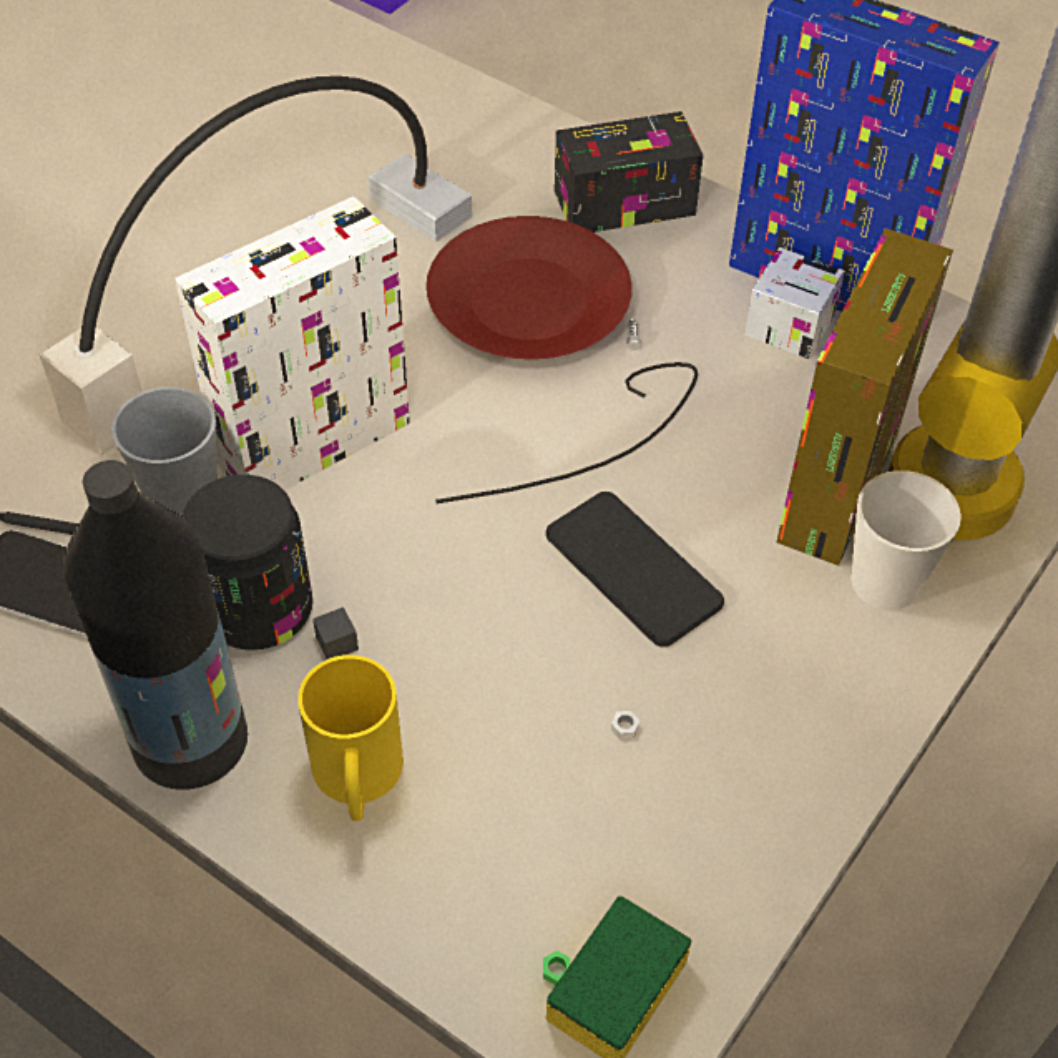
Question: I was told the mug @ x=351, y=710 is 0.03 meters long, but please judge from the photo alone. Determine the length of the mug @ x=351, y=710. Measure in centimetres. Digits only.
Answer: 11.1

